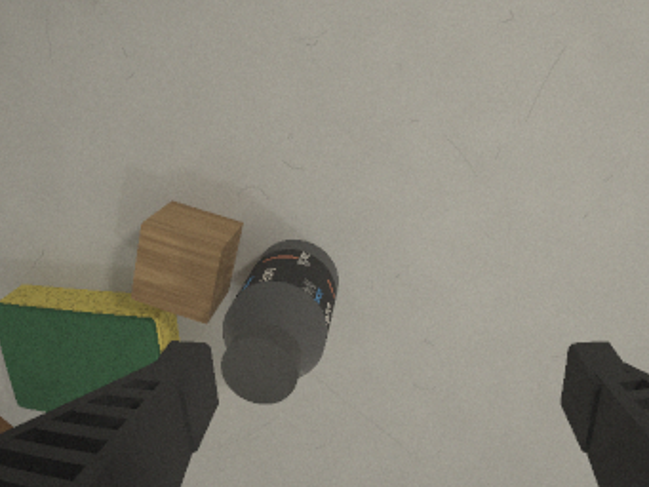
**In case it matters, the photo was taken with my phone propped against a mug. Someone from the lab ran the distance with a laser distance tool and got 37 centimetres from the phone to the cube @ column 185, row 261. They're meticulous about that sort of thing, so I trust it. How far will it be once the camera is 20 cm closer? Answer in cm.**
17 cm.

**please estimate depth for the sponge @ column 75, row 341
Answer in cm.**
41.2 cm.

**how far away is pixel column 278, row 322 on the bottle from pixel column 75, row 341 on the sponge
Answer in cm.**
19.1 cm.

